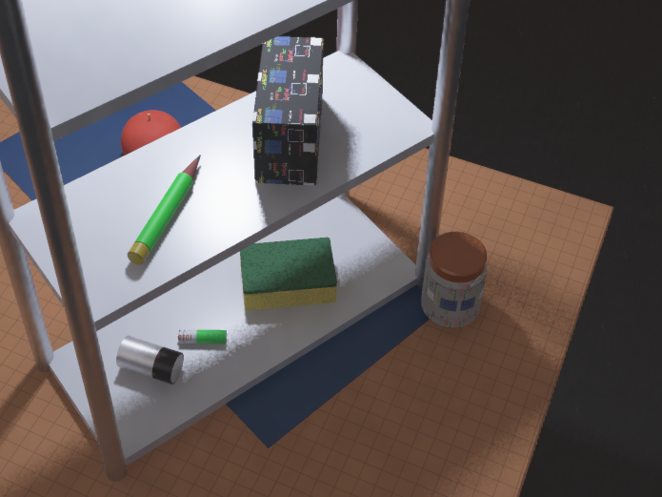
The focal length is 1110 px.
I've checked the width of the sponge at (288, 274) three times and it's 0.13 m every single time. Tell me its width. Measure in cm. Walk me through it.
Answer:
Actual span = 13.0 cm (as stated)
Answer: 13.0 cm
